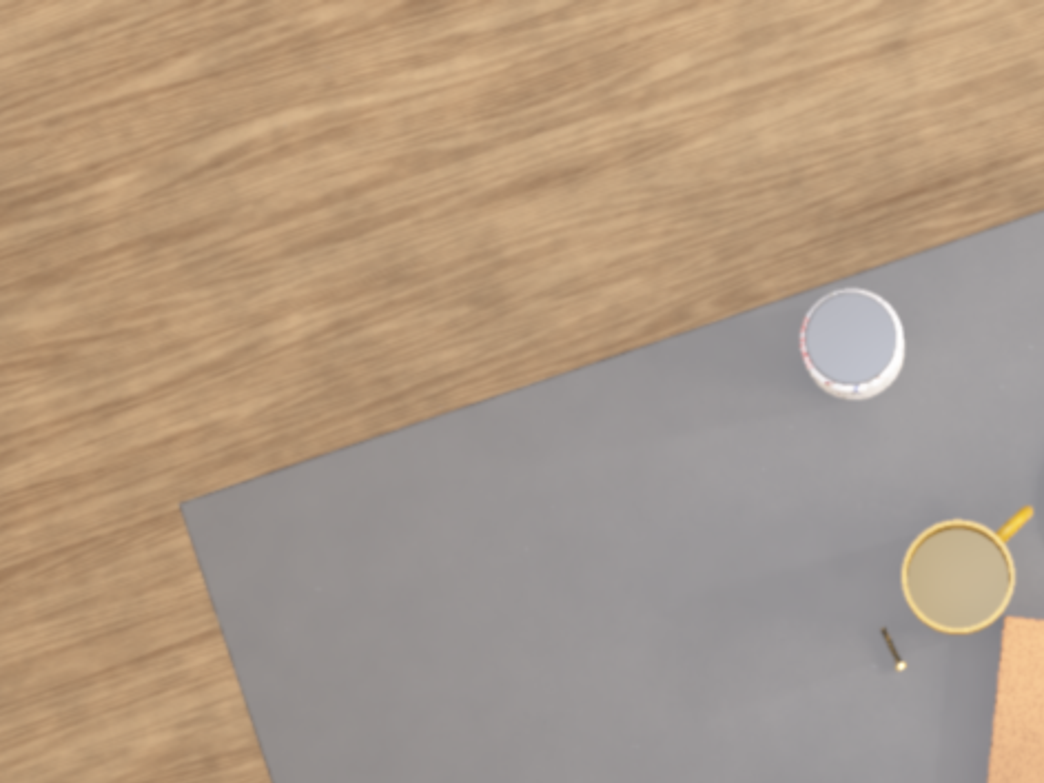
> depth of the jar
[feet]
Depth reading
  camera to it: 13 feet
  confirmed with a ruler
13 feet
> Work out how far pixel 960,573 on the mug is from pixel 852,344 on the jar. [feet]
0.8 feet
